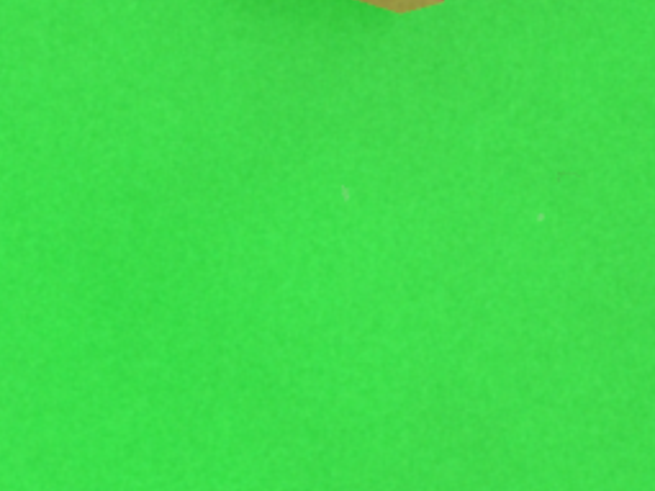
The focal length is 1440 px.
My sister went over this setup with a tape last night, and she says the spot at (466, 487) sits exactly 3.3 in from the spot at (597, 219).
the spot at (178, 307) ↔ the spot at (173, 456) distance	1.6 in.
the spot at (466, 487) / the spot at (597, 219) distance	3.3 in.
